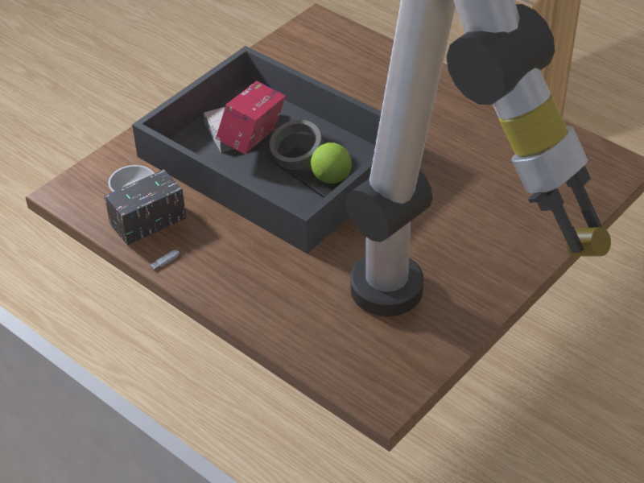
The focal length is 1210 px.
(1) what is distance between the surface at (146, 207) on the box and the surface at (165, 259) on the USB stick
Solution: About 0.09 m.
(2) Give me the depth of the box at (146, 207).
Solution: About 2 m.
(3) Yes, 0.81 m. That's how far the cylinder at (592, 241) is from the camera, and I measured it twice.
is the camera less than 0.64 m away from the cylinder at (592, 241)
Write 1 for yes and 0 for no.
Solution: 0
